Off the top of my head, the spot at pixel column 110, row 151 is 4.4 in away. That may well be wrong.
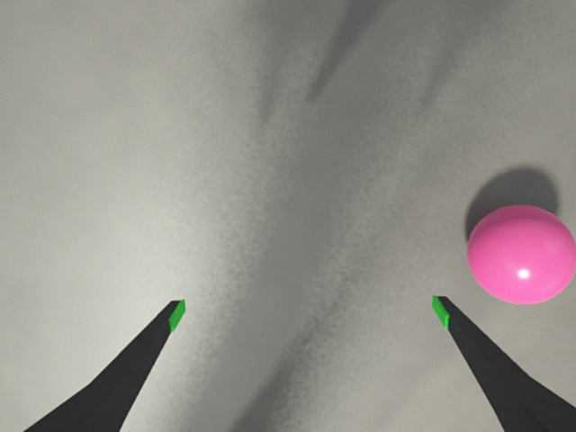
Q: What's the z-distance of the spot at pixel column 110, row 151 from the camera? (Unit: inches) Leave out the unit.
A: 9.8
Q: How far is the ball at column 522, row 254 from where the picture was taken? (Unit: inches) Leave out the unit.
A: 8.1
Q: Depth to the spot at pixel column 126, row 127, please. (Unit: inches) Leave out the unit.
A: 9.6
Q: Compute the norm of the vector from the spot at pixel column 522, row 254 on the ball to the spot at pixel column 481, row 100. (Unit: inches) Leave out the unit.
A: 3.7
